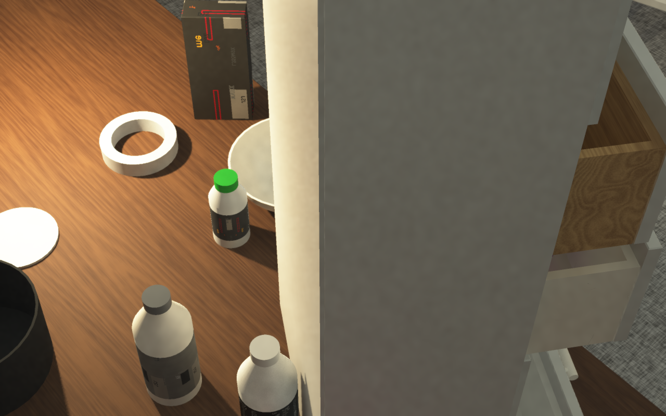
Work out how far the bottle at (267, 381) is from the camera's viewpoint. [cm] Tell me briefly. About 98.4 cm.
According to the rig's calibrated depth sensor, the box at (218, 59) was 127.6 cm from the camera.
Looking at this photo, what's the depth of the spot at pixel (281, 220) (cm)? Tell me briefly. Depth: 94.1 cm.
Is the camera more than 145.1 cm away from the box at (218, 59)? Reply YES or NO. NO
